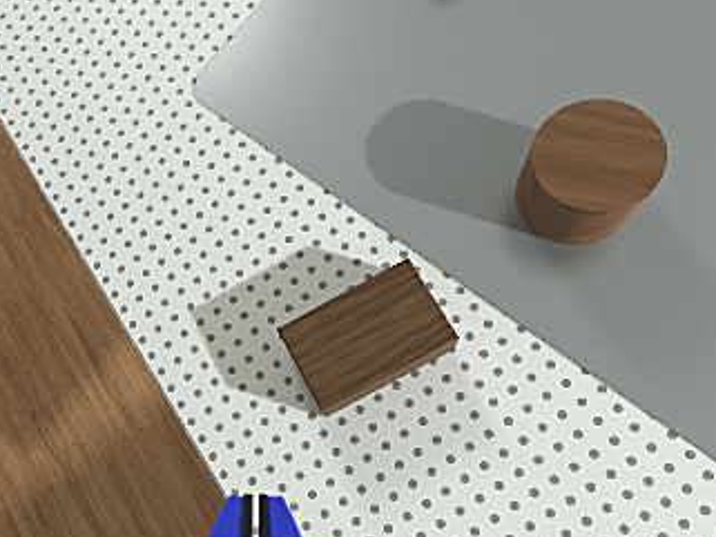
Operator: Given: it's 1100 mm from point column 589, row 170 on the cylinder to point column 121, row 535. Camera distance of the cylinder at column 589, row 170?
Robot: 388 mm
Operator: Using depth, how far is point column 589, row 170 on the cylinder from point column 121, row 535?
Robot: 1100 mm
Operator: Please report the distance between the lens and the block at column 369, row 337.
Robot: 377 mm
